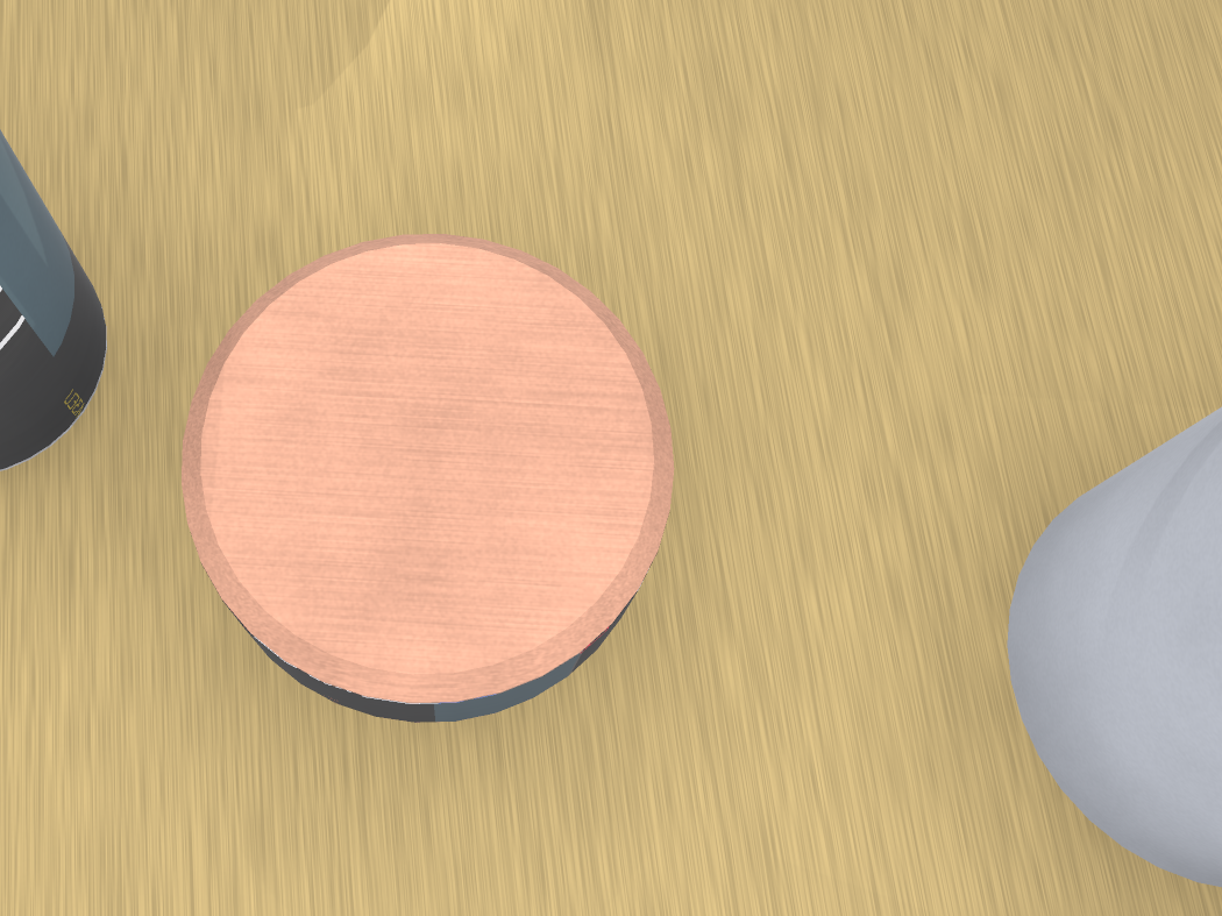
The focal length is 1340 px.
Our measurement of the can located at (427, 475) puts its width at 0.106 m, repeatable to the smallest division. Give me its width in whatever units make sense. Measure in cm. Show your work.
True size = 10.6 cm (given)
No estimate is needed, so the answer is 10.6 cm.
